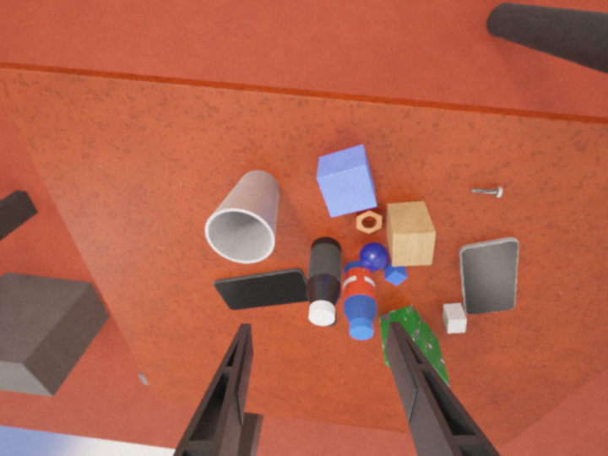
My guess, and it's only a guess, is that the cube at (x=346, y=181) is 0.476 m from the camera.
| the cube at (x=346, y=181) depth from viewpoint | 0.333 m |
